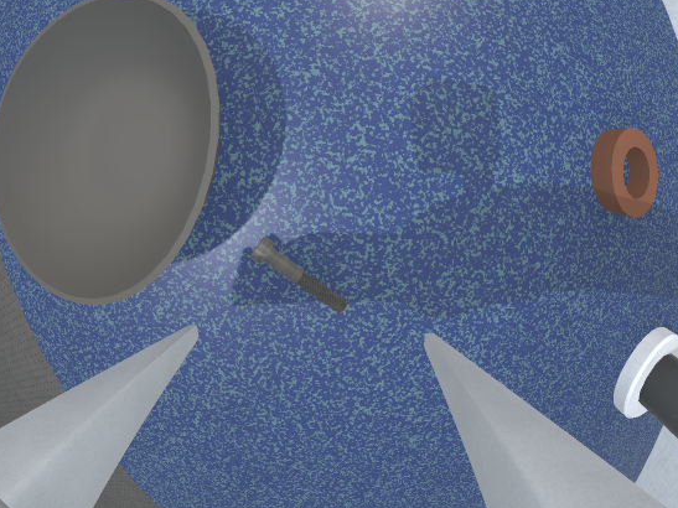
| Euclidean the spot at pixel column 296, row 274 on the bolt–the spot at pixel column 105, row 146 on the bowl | 126 mm |
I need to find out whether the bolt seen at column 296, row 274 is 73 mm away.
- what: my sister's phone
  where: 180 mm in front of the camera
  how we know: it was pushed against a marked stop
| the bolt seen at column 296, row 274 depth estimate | 151 mm |
